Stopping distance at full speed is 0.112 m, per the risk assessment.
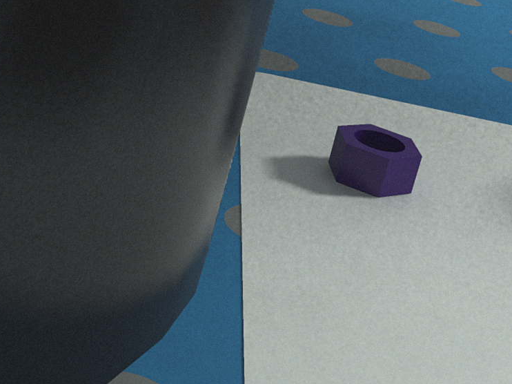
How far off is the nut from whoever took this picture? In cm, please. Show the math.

Actual size: about 2.1 cm
Edge pixels: (332, 148), (416, 173)
Size in the image = sqrt((416 - 332)^2 + (173 - 148)^2) = 88 px
Focal length: about 1060 px
Distance = focal length * actual size / size in the image = 1060 * 2.1 / 88 = 25.3 cm
